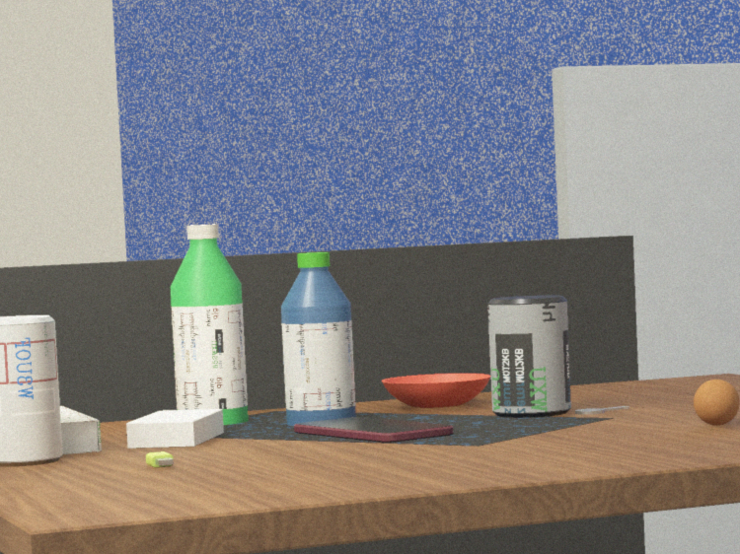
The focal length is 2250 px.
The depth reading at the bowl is 7.2 feet.
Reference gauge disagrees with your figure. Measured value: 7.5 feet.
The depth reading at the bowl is 7.5 feet.
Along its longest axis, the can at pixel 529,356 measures 0.4 feet.
